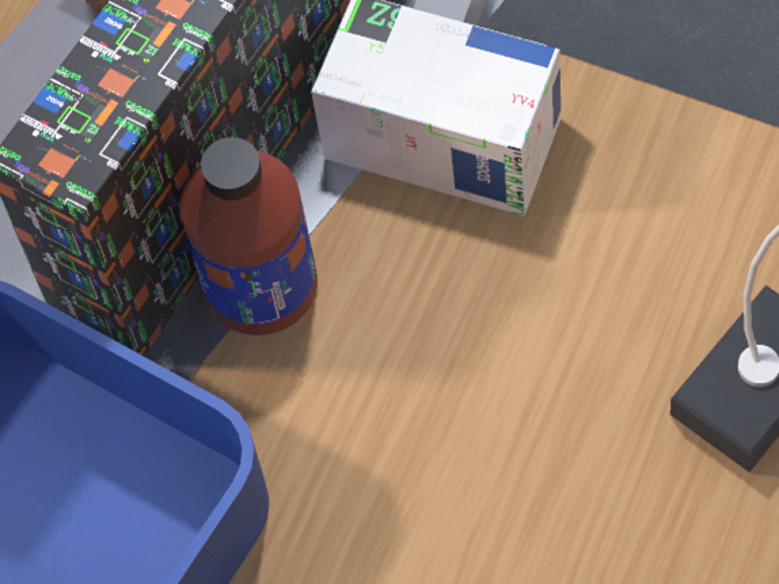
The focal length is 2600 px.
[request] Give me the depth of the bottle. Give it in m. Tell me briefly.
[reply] 1.35m from the camera.
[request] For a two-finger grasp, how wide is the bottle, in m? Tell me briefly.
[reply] Roughly 0.06m.
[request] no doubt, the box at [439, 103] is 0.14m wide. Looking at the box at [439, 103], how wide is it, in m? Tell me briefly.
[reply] 0.14m wide.
